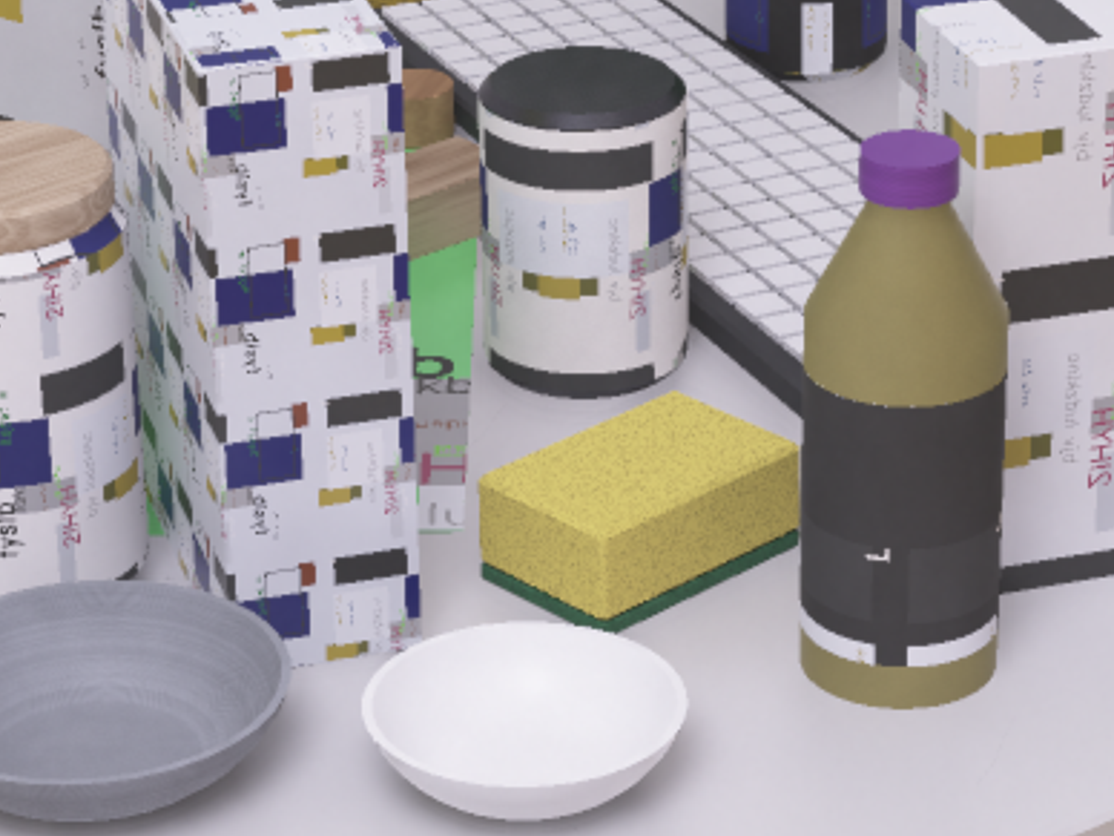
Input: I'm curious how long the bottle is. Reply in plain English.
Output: Along its longest axis, the bottle measures 18 centimeters.
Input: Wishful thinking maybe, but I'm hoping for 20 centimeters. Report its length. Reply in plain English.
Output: The true length of the bottle, not its pixel size, is 18 centimeters.
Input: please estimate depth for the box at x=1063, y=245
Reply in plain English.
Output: In camera coordinates, the box at x=1063, y=245 has a depth of 127 centimeters.
